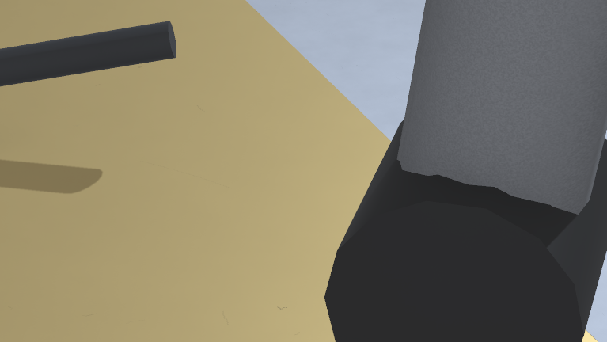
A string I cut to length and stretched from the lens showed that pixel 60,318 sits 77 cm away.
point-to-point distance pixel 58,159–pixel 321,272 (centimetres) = 15.1
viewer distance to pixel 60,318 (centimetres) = 77
